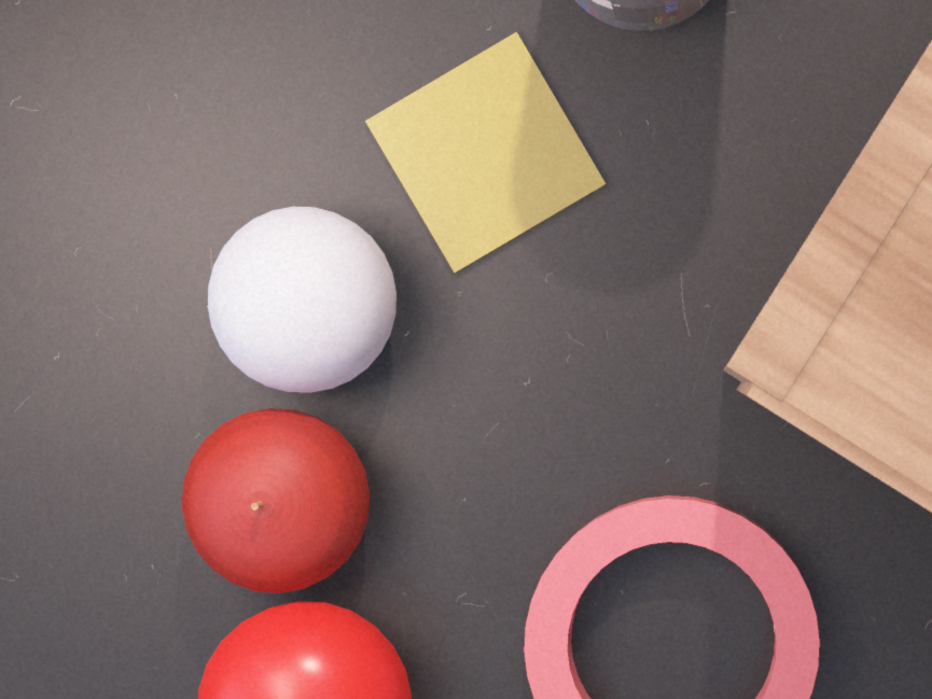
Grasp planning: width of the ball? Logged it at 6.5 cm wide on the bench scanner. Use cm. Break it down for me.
Physical span ≈ 6.5 cm (given)
So the width is 6.5 cm.
